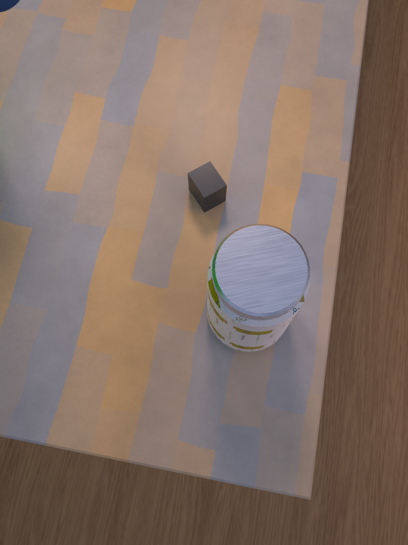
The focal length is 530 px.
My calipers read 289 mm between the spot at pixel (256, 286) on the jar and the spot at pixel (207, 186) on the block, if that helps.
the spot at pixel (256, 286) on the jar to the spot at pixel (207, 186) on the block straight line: 289 mm
